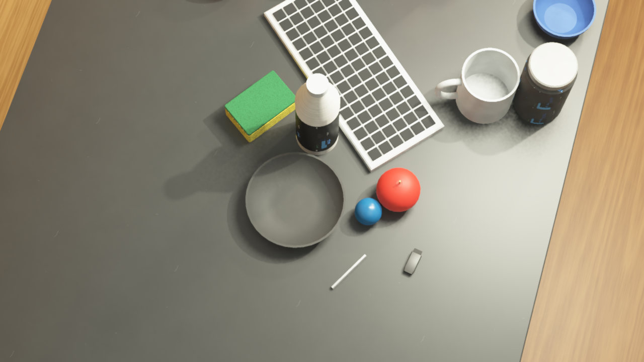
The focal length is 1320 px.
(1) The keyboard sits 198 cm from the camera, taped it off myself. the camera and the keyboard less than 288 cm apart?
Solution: yes
